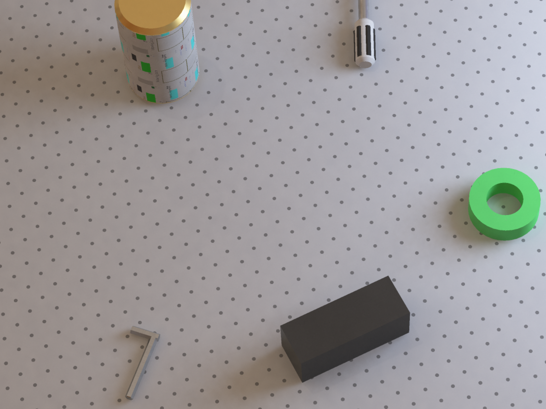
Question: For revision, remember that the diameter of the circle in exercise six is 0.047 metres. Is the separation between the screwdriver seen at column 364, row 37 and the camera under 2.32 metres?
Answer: yes

